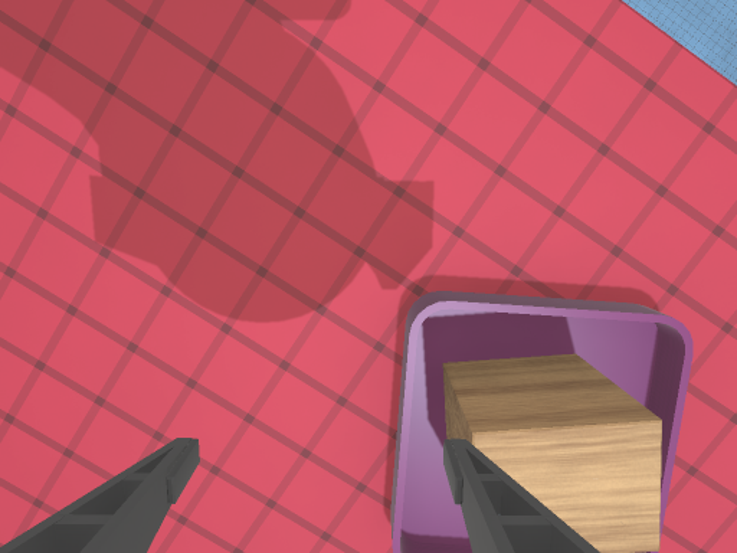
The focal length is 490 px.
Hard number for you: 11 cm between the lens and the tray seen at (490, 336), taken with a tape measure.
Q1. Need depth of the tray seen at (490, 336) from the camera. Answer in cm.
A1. 11 cm

